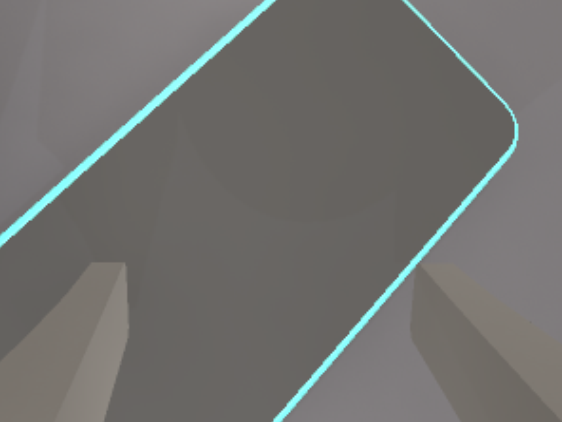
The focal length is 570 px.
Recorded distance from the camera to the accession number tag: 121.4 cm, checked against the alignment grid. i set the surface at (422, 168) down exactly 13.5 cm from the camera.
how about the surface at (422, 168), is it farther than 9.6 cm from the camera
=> Yes
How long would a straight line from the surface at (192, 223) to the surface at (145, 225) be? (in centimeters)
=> About 1 cm
